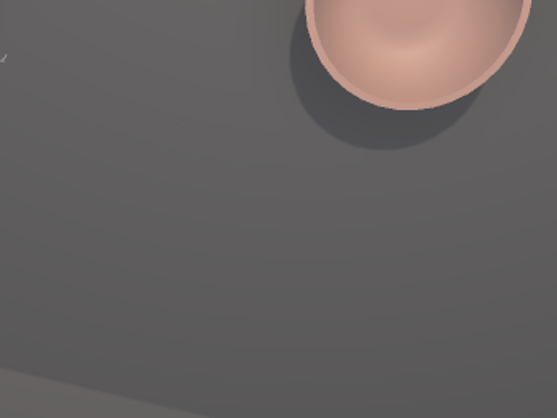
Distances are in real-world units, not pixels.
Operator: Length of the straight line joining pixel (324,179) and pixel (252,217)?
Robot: Around 3.9 centimetres.
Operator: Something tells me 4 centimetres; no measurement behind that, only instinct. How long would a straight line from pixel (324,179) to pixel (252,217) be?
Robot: I get 3.9 centimetres.
